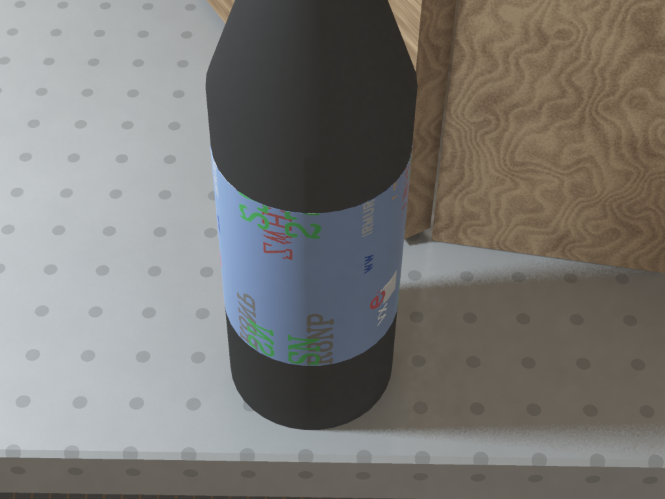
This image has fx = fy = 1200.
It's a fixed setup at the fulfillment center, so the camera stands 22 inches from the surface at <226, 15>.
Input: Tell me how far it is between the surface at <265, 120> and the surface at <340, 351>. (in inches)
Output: Roughly 4 inches.
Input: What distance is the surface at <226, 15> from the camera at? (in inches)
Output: 22 inches.
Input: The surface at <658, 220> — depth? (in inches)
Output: Roughly 17.9 inches.
